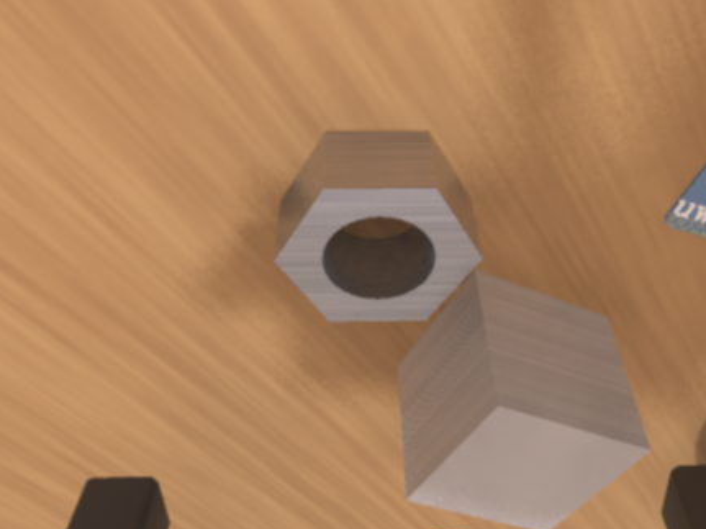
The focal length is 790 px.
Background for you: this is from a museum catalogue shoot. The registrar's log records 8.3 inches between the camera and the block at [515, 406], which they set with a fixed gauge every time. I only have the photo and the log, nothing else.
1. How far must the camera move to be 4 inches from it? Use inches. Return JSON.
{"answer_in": 4.3}
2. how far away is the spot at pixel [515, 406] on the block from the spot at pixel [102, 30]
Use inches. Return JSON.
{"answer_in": 5.6}
